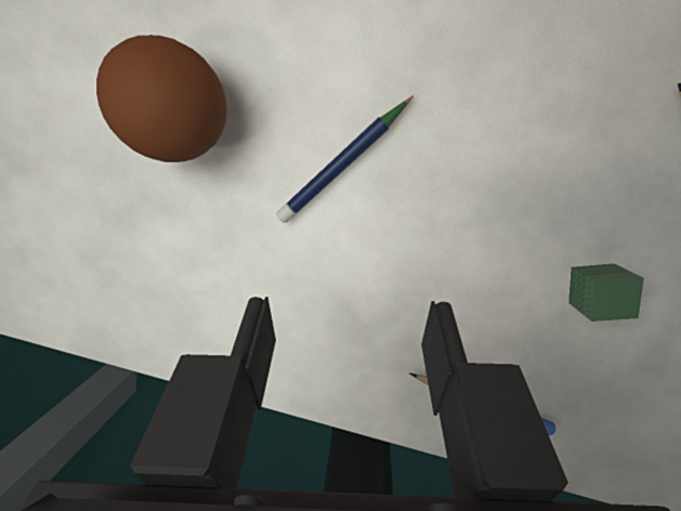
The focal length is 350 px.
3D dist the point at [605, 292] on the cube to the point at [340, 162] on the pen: 6.2 in
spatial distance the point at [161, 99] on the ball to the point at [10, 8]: 5.3 in
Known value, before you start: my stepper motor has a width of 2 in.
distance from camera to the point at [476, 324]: 8.8 in
